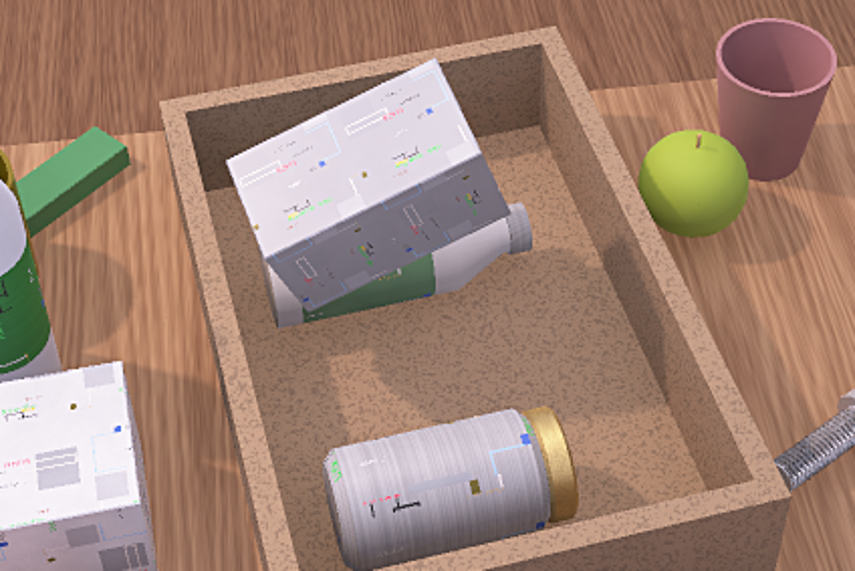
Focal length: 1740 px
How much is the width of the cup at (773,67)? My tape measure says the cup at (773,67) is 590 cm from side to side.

That 590 cm doesn't fit this picture. I'd estimate 6.4 cm.

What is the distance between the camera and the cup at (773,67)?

Approx. 112.9 cm

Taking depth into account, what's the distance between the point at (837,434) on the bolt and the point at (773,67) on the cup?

Approx. 27.6 cm

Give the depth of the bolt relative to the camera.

Approx. 95.5 cm

